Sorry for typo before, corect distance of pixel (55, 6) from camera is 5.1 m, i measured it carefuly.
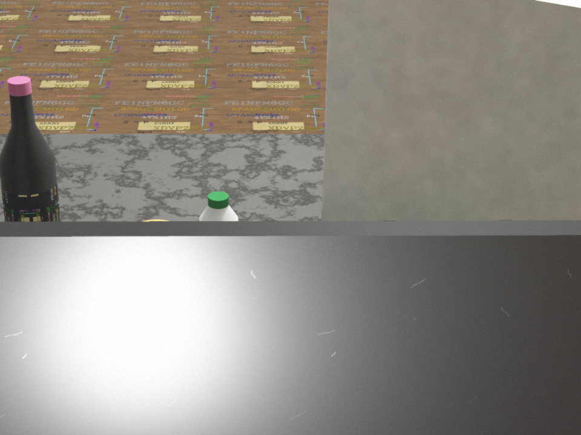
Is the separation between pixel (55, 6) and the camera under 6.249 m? yes
